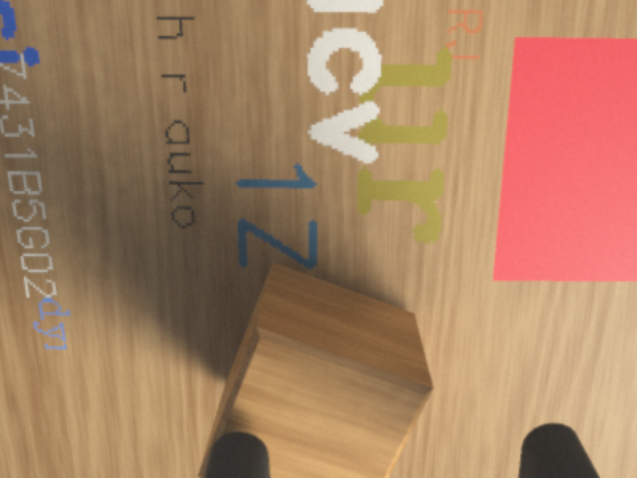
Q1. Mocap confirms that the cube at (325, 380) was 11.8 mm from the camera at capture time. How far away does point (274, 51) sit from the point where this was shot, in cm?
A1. 13.3 cm

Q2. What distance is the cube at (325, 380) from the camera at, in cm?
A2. That 11.8 mm doesn't fit this picture. I'd estimate 11.8 cm.

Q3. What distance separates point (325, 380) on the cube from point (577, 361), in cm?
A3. 6.9 cm

